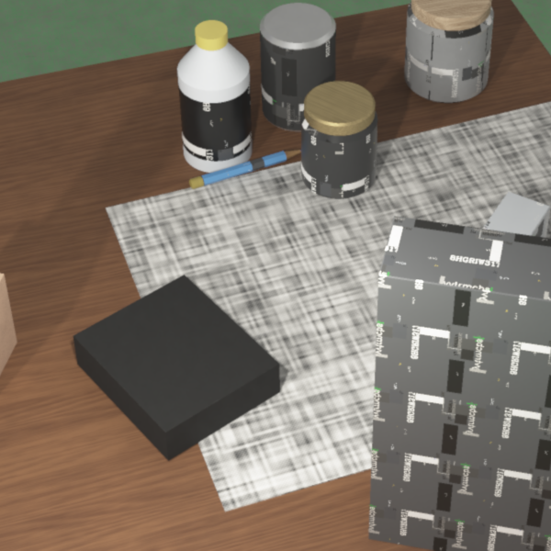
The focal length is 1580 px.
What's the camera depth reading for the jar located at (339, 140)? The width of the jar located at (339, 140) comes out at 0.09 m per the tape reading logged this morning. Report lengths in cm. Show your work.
Actual size ≈ 9.0 cm (given)
Opposite edges: (301, 140), (376, 140)
Size in the image = 376 − 301 = 75 px
Depth = focal length × actual size ÷ size in the image = 1580 × 9.0 ÷ 75 = 189.6 cm
